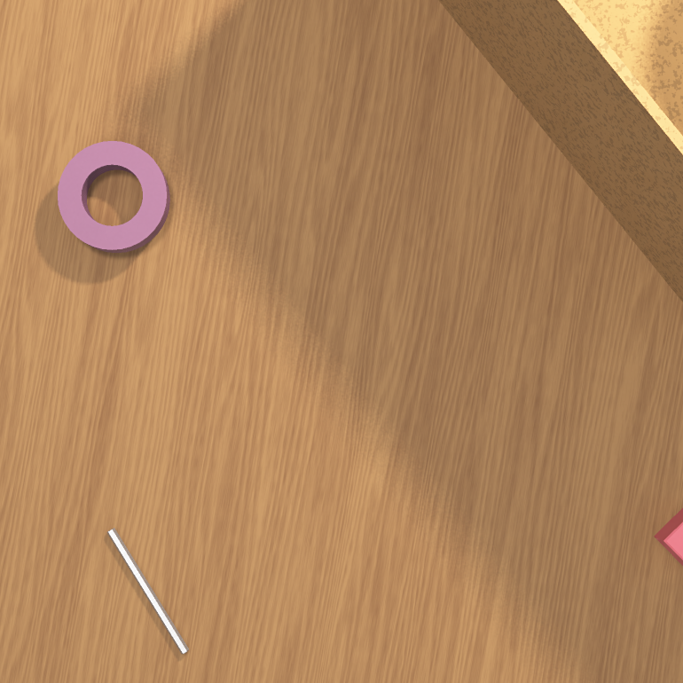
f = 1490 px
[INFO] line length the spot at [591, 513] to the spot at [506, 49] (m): 0.246
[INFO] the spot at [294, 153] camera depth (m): 0.792
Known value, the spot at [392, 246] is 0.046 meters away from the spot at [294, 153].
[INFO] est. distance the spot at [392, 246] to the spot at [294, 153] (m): 0.046
